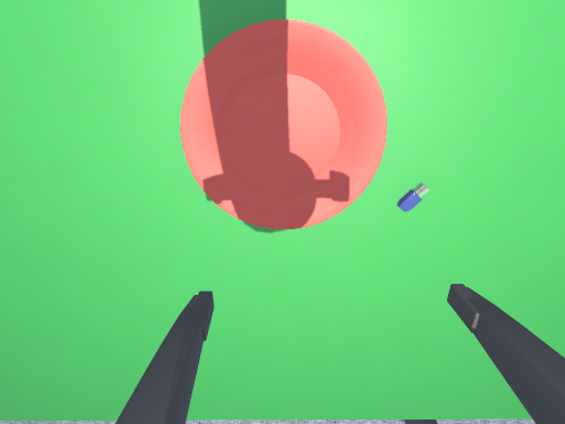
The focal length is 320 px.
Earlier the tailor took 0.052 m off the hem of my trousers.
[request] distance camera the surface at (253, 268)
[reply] 0.48 m
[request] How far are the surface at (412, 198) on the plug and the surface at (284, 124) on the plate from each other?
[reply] 0.195 m
